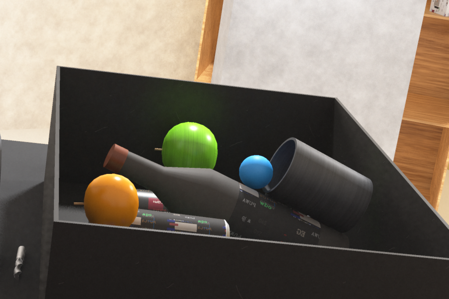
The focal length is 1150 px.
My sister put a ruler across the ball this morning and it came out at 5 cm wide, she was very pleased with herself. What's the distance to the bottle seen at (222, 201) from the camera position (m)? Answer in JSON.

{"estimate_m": 1.69}

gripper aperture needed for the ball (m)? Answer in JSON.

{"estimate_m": 0.05}

